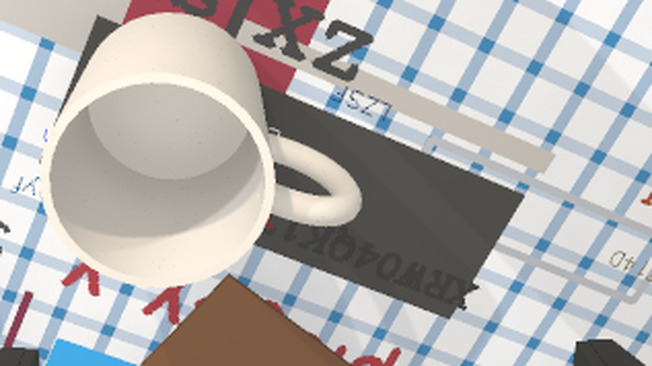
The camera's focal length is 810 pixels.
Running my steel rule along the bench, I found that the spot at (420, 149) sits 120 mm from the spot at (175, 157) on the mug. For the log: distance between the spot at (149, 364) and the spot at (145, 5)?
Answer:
roughly 193 mm
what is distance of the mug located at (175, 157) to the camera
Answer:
roughly 385 mm
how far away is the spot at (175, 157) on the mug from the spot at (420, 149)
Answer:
120 mm
